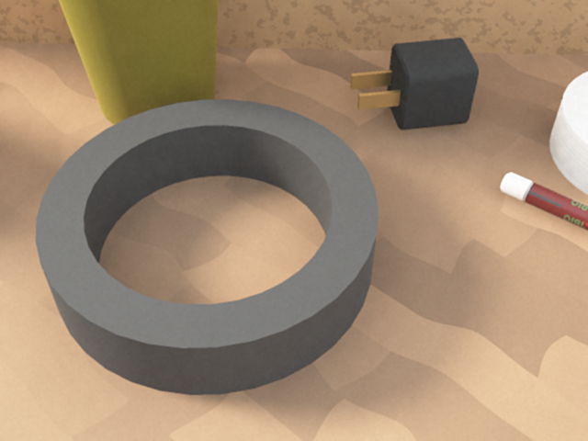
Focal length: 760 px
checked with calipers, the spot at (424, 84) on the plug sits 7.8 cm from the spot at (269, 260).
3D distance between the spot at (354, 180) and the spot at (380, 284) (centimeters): 3.1
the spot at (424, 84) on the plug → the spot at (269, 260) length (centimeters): 7.8
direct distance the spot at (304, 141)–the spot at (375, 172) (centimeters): 3.3
